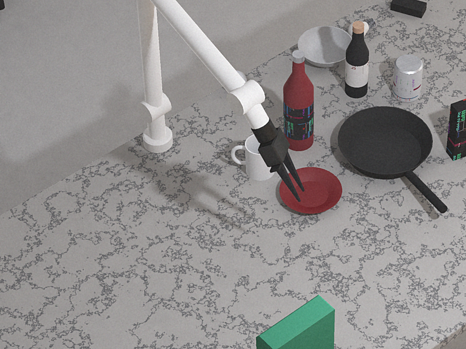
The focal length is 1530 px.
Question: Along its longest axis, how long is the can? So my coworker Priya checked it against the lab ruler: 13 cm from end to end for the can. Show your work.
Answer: Actual size = 13.0 cm, as given
No estimate is needed, so the answer is 13.0 cm.
